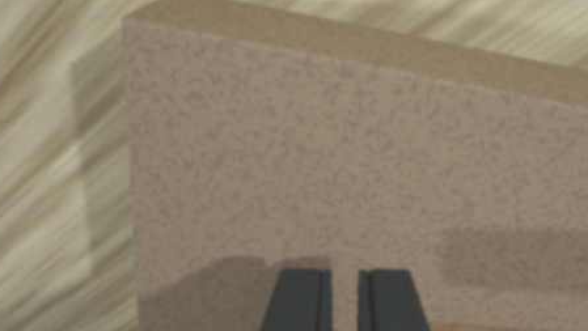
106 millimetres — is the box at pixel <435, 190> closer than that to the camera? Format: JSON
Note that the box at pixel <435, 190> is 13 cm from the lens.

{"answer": false}

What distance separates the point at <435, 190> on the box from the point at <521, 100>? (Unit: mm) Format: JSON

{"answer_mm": 36}

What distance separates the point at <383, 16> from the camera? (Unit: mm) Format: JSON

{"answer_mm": 147}

